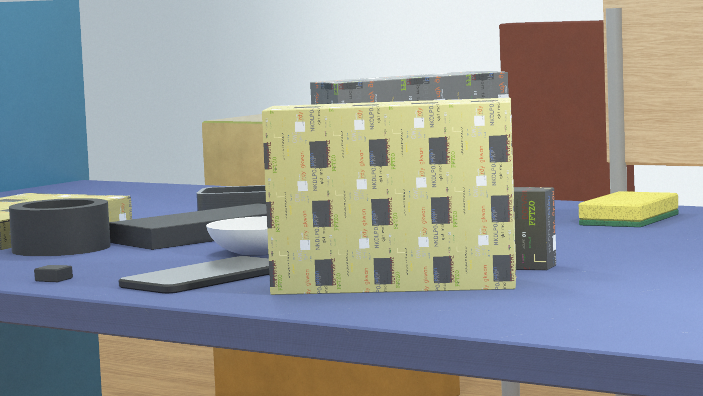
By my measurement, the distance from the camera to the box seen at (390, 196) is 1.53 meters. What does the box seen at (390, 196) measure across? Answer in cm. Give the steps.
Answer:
Distance = 153.0 cm (as stated)
Edge pixels: (266, 201), (513, 193)
Size in pixels = sqrt((513 - 266)^2 + (201 - 193)^2) = 247 px
Focal length: about 1800 px
Real size = distance * size in pixels / focal length = 153.0 * 247 / 1800 = 21.0 cm
